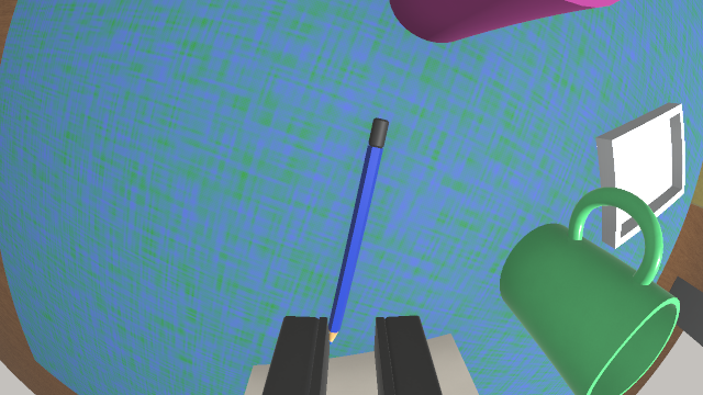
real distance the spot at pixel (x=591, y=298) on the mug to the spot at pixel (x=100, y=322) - 34.8 cm
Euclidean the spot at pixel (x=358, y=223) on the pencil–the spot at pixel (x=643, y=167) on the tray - 23.1 cm
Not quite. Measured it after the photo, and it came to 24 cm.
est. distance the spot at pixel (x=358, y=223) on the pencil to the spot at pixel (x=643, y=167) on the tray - 24 cm
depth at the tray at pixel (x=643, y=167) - 16 cm
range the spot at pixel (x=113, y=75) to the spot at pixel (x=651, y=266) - 31.4 cm
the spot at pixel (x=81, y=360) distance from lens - 20.5 cm
